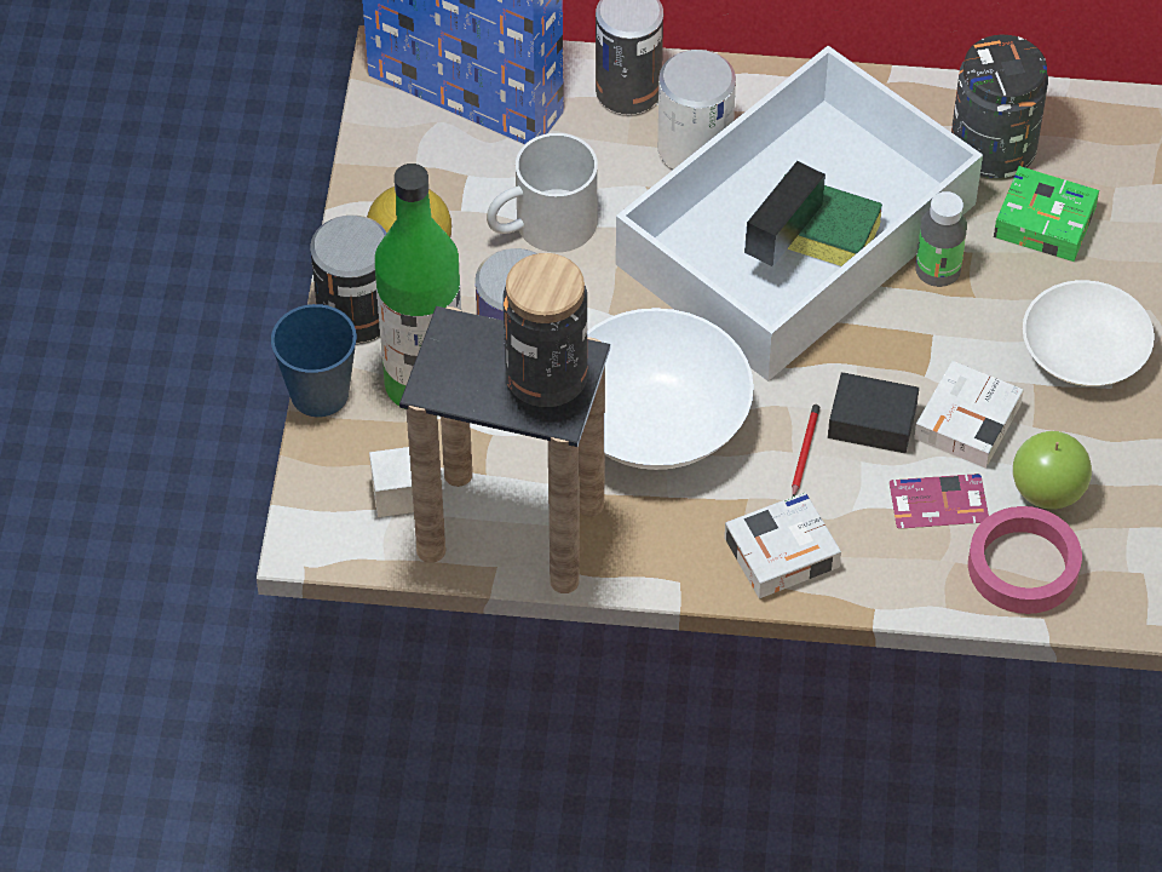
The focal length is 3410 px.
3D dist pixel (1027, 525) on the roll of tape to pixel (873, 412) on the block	0.18m.
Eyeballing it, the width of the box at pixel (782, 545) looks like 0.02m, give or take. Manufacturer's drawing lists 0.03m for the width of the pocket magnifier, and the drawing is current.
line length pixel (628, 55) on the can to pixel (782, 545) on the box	0.55m.
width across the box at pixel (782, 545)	0.09m.
